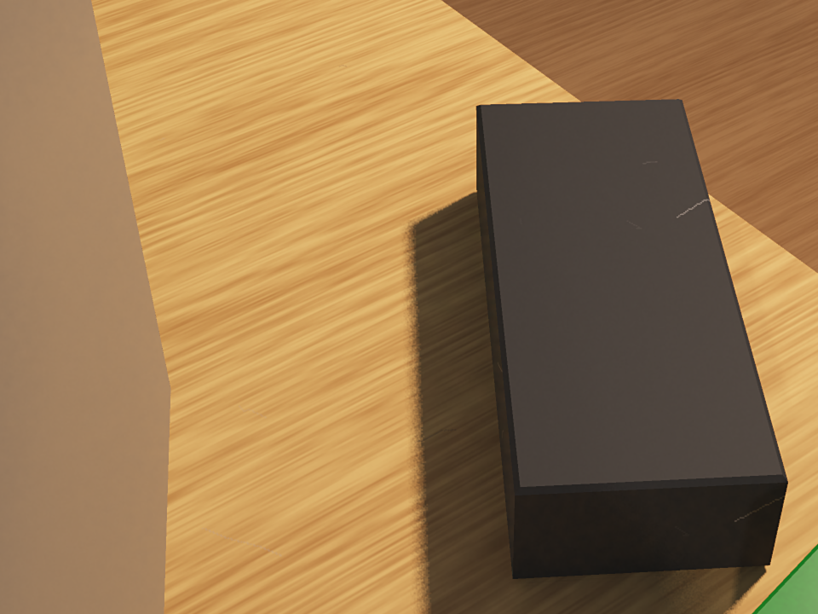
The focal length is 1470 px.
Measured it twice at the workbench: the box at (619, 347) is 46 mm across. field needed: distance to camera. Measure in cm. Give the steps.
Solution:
Actual span: about 4.6 cm (from the question)
Opposite edges: (491, 347), (743, 323)
Apparent span = sqrt((743 - 491)^2 + (347 - 323)^2) = 253 px
Depth = focal length * actual span / apparent span = 1470 * 4.6 / 253 = 26.7 cm
